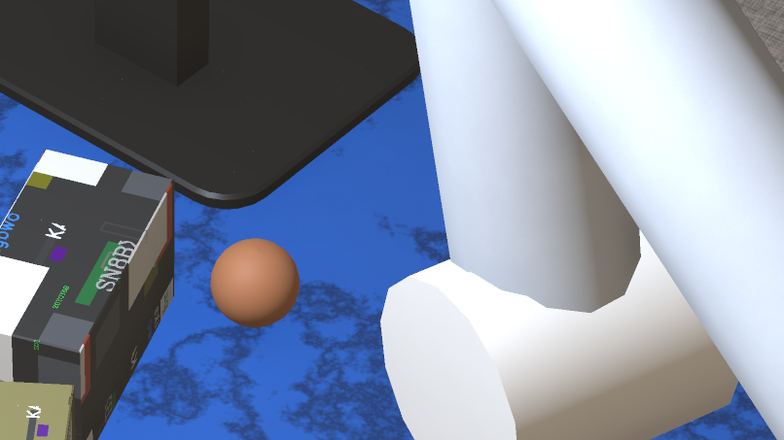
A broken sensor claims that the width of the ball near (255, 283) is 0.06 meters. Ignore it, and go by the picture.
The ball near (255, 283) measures 0.04 meters across.
